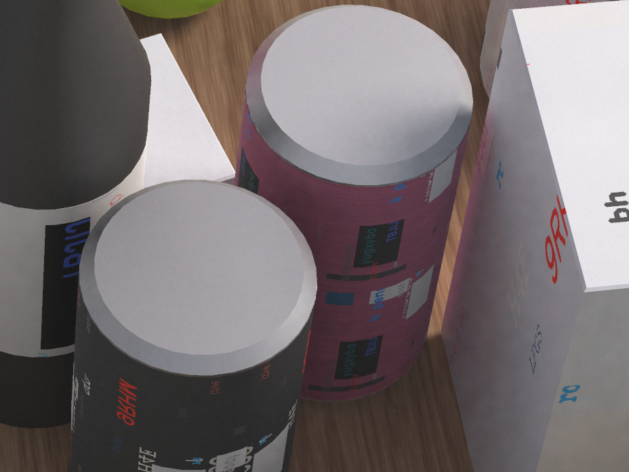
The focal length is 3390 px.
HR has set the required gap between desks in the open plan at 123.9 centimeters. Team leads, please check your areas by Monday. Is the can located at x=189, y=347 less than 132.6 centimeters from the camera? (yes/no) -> Yes.
